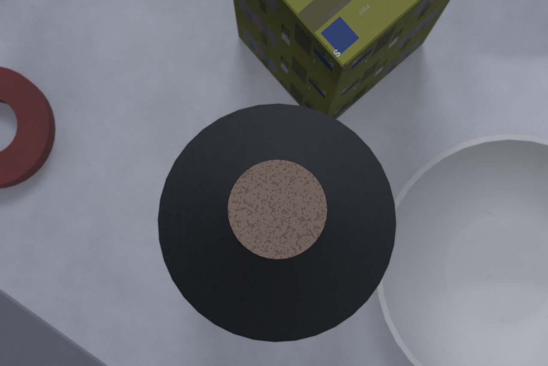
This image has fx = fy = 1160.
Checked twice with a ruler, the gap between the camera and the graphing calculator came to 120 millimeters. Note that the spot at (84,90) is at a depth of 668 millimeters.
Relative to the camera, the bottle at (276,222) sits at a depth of 351 millimeters.
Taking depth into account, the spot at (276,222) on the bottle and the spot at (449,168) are 301 millimeters apart.
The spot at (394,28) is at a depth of 484 millimeters.
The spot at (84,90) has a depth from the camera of 668 millimeters.
